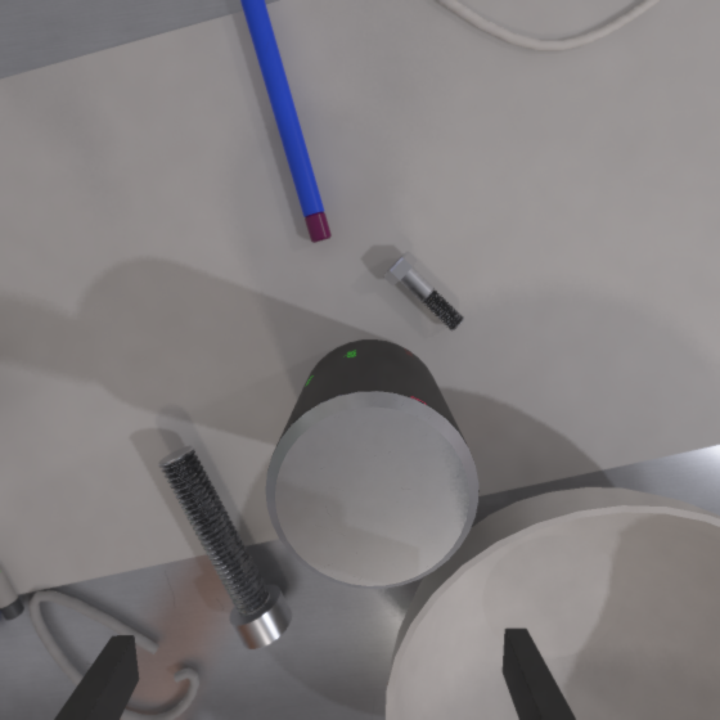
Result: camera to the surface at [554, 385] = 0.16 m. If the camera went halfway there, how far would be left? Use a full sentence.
It works out to 0.08 m.
